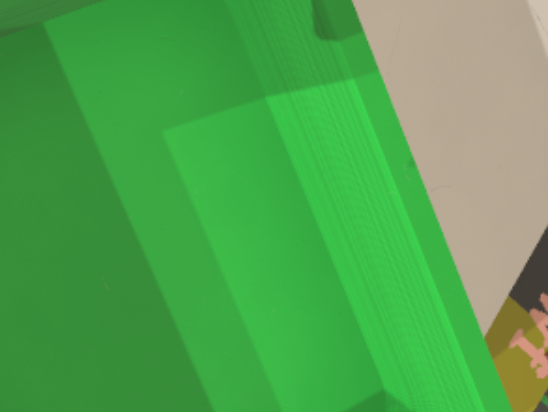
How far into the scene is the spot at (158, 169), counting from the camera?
I'd estimate 239 millimeters.

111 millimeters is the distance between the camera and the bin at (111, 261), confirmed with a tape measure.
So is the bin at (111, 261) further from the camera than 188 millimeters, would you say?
no

